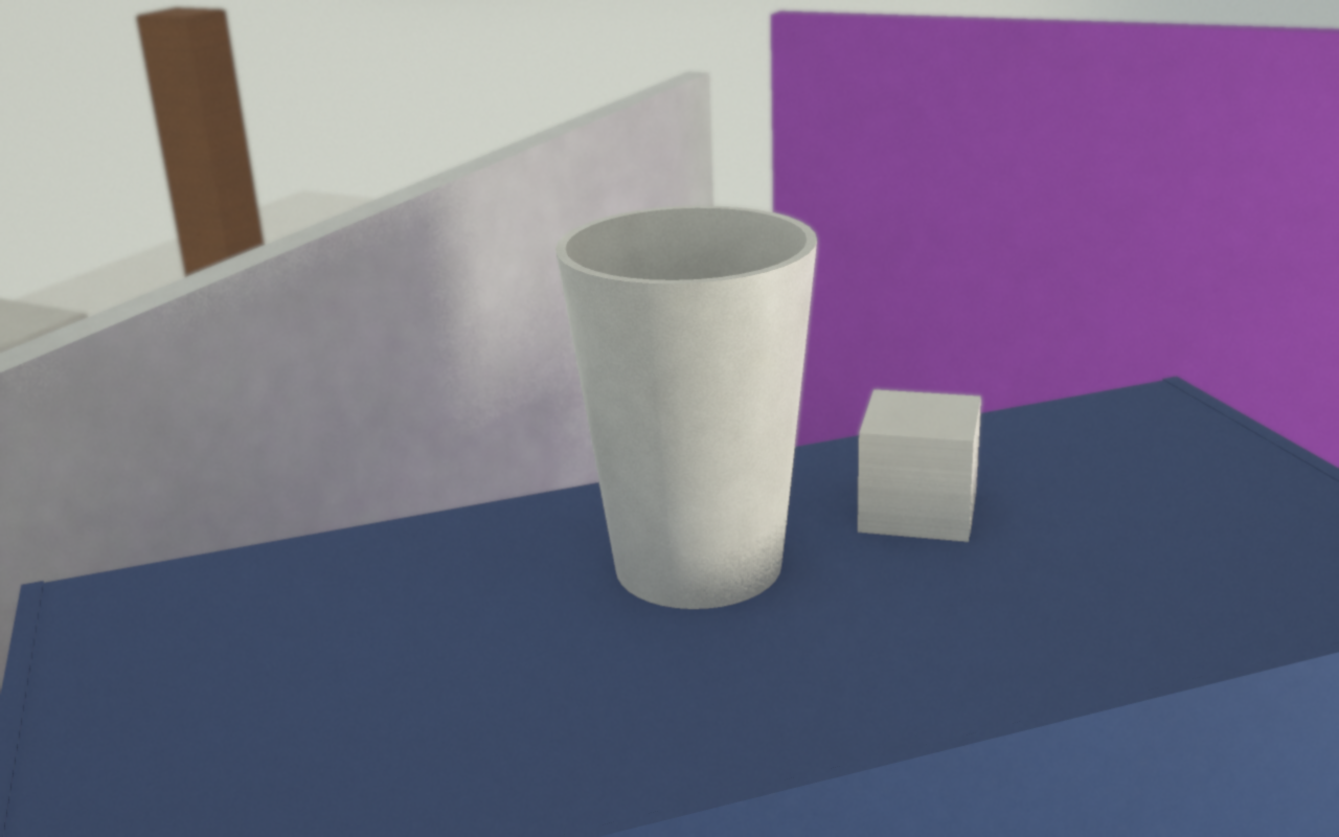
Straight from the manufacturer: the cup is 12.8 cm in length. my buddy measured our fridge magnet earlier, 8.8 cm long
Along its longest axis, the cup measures 12.8 cm.
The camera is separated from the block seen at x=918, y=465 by 47.5 cm.
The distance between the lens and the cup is 41.1 cm.
